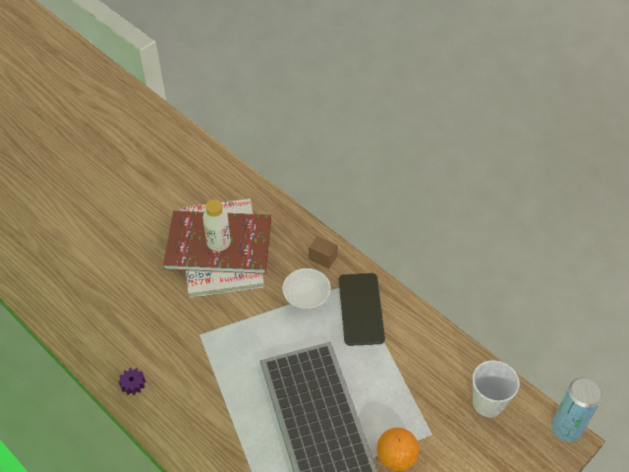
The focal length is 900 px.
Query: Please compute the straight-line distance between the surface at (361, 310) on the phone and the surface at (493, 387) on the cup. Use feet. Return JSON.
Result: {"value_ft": 1}
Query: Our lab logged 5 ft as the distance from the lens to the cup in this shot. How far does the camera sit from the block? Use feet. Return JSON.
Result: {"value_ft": 5}
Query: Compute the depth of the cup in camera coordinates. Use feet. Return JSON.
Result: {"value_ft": 5}
